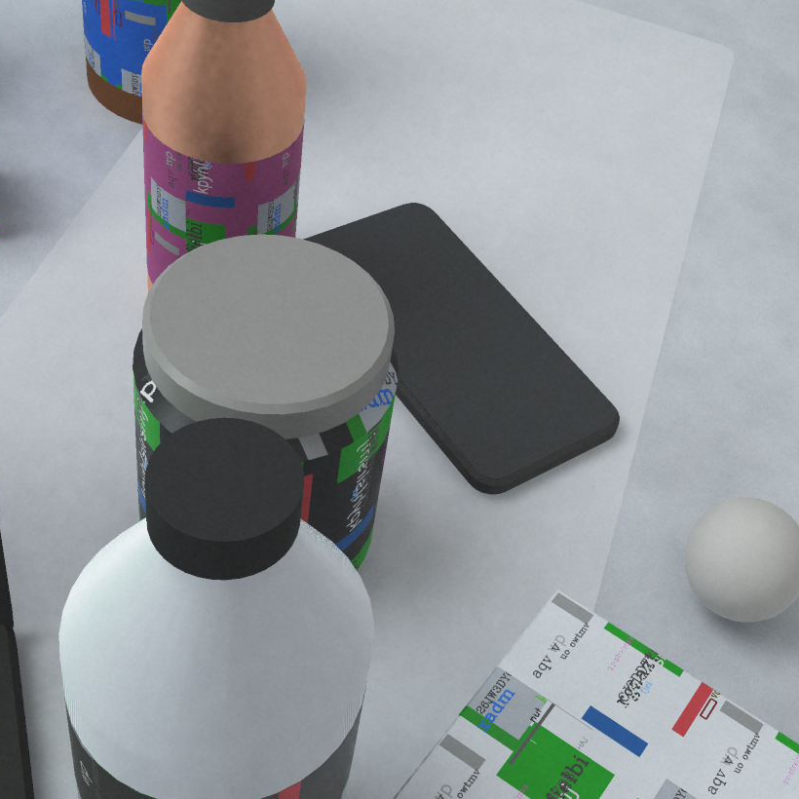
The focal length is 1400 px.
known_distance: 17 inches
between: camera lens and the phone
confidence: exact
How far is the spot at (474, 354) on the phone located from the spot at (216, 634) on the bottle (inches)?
~8.5 inches
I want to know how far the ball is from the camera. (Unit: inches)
~14.6 inches
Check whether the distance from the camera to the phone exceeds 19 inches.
No
